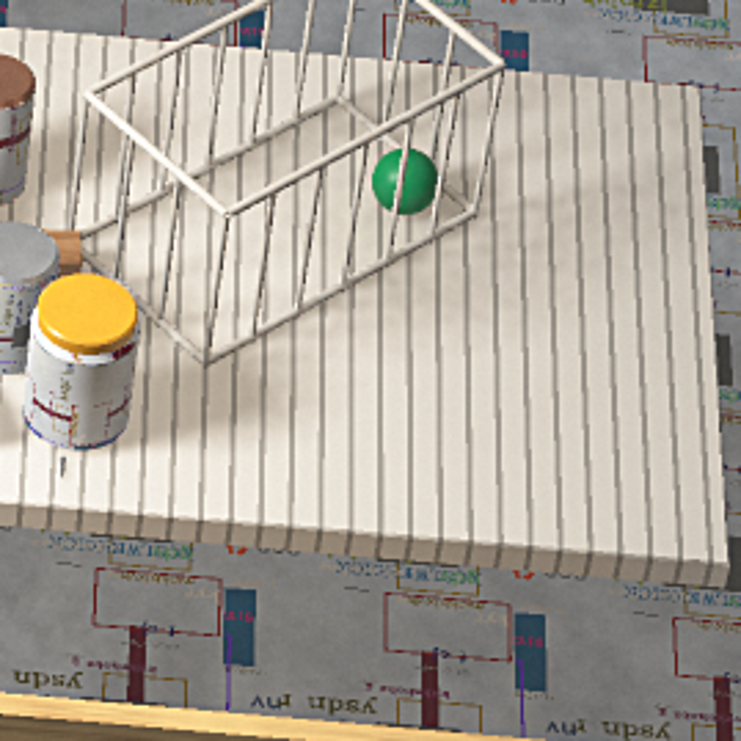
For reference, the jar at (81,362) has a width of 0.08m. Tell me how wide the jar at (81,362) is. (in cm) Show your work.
Physical size = 8.0 cm (from the question)
Answer: 8.0 cm
